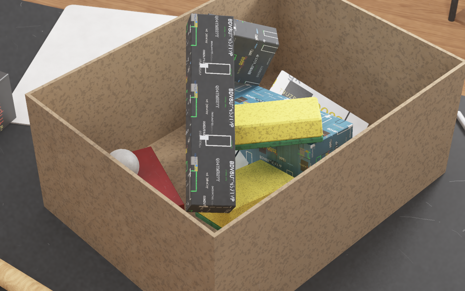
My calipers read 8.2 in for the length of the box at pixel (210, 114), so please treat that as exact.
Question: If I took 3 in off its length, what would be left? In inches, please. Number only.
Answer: 5.2

